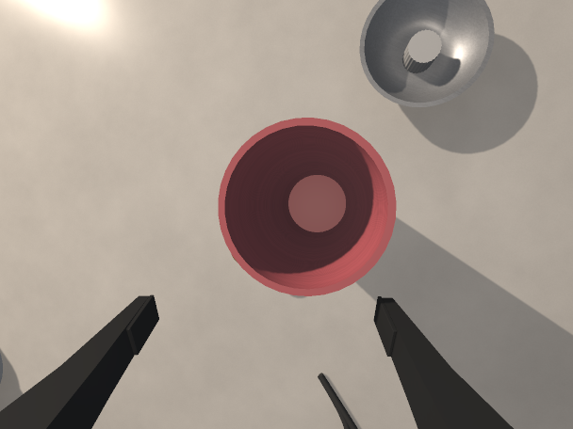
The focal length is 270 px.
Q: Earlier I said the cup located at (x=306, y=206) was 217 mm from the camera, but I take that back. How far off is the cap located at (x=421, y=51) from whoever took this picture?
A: The camera is 176 mm from the cap located at (x=421, y=51).
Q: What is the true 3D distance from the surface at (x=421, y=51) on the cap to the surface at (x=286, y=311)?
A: Around 210 mm.
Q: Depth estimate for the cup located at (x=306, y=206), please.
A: About 210 mm from the camera.
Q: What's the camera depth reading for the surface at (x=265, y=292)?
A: Depth: 223 mm.
